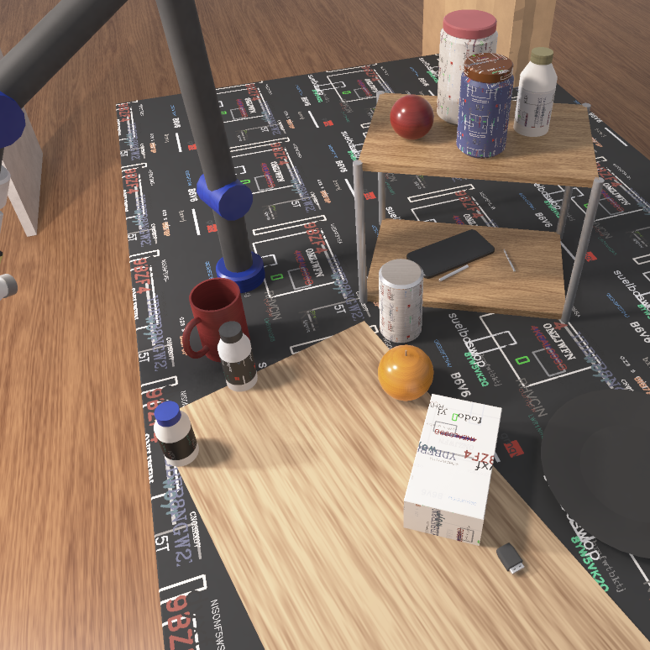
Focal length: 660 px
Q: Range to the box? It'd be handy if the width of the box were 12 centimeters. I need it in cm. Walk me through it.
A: True size ≈ 9.2 cm
Endpoints: (414, 461), (491, 476)
Size in pixels = √((491 - 414)² + (476 - 461)²) = 78 px
Depth = focal length · true size / size in pixels = 660 · 9.2 / 78 = 77.8 cm
